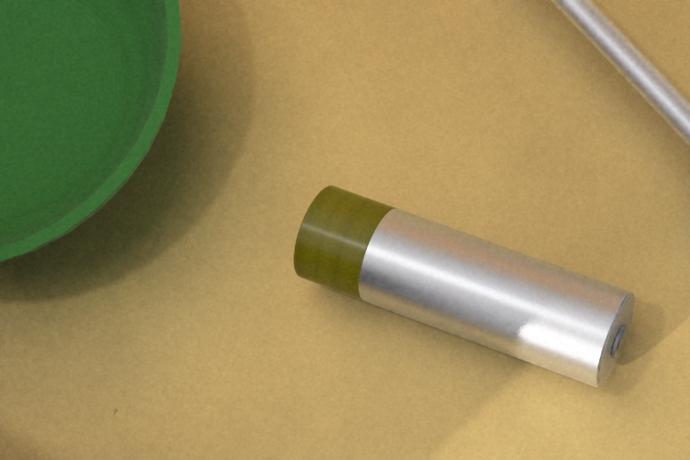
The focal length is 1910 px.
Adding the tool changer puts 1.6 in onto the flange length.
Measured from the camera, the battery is 15.4 in away.
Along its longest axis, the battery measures 2.8 in.
